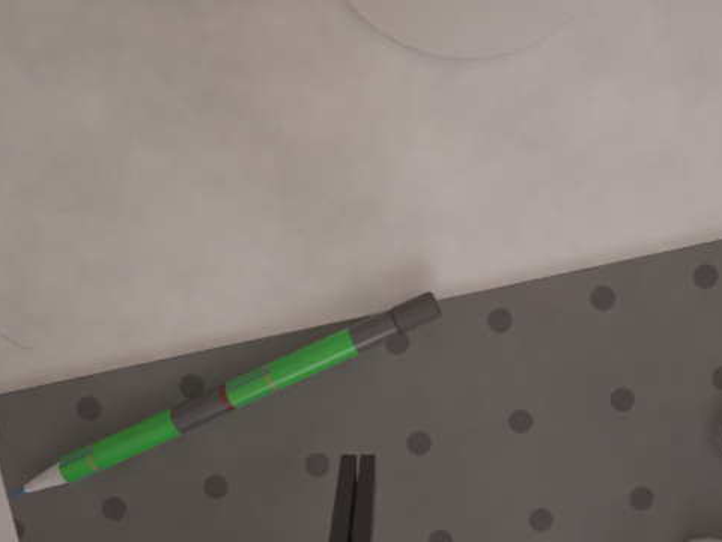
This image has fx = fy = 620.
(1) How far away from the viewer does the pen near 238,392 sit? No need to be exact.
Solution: 19 cm.
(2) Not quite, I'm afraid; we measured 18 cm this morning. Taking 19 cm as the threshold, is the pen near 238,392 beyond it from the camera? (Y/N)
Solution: N.
